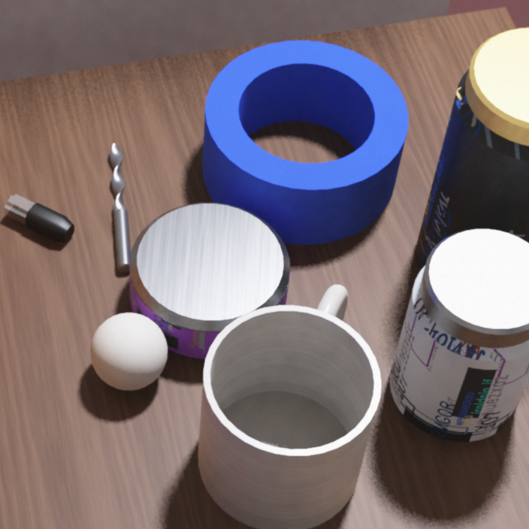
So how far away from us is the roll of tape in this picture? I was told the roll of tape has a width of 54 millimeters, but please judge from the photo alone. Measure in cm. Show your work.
Real size: about 10.9 cm
Opposite edges: (204, 134), (402, 151)
Size in pixels = sqrt((402 - 204)^2 + (151 - 134)^2) = 199 px
Focal length: about 1380 px
Depth = focal length * real size / size in pixels = 1380 * 10.9 / 199 = 75.6 cm
